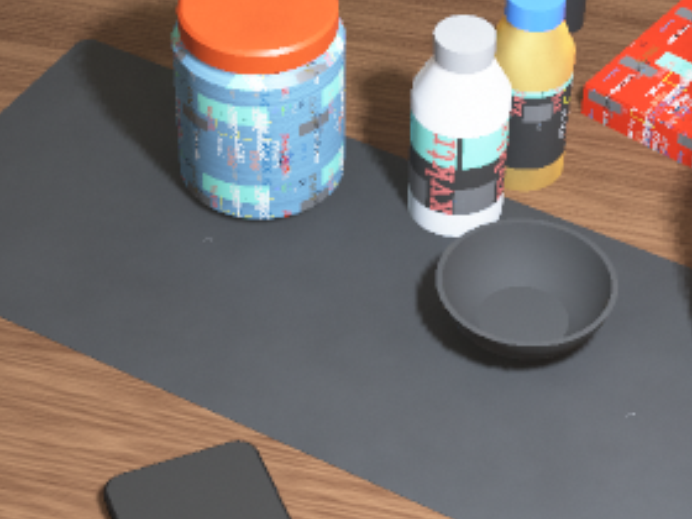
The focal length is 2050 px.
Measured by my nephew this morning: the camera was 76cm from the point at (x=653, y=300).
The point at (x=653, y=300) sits 76cm from the camera.
